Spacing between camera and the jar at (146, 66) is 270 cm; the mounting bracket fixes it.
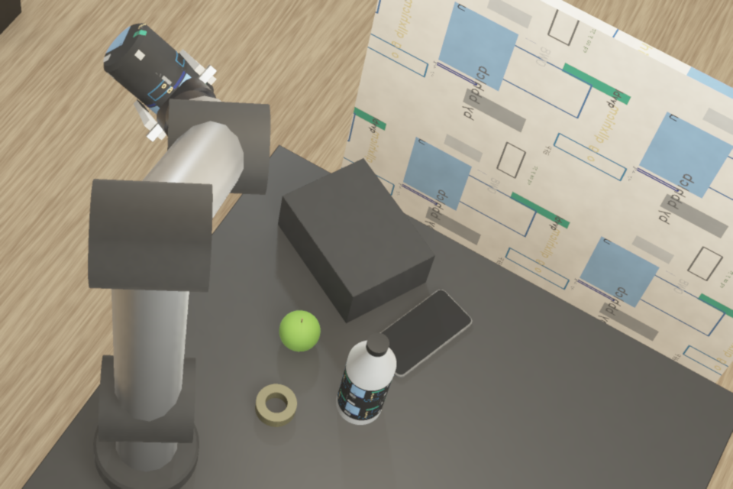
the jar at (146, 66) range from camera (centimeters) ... 270
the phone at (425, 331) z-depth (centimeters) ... 301
